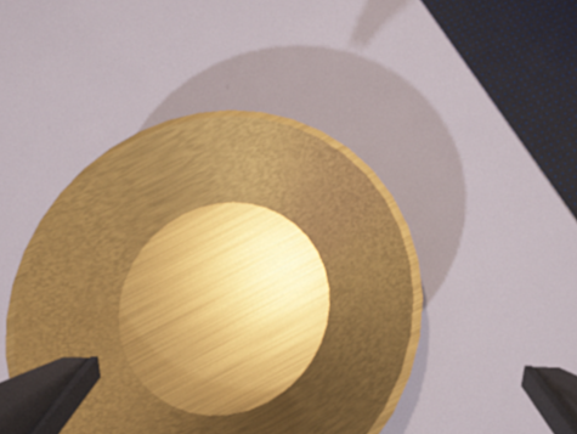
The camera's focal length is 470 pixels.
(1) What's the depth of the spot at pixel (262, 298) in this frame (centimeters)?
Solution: 18.6
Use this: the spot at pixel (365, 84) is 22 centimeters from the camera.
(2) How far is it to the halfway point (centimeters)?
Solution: 11
